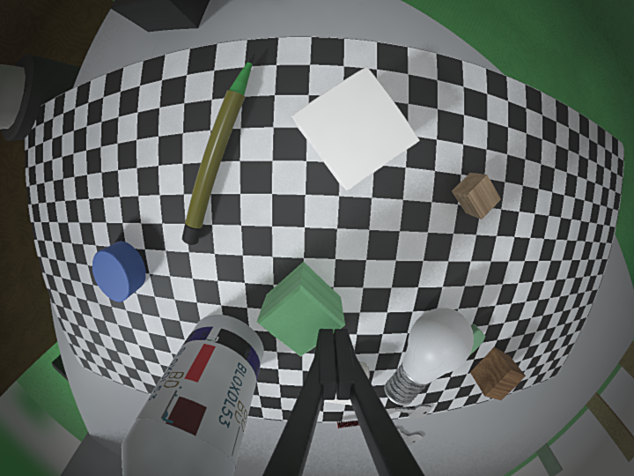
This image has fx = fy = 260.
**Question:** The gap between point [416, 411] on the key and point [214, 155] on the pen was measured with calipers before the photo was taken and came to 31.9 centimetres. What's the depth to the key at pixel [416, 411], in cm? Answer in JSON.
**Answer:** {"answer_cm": 23.2}

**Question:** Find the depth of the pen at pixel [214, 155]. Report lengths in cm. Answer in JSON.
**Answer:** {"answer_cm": 14.9}

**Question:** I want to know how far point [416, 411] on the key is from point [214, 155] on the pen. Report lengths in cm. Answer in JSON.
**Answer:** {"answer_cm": 31.9}

